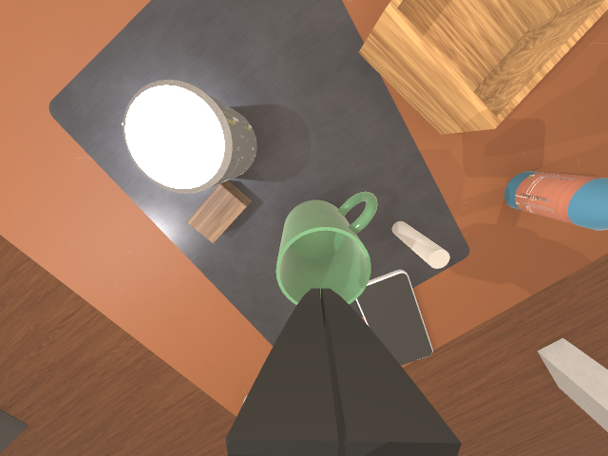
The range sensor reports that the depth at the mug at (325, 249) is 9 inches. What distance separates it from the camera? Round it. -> 9 inches.
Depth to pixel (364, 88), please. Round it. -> 7 inches.
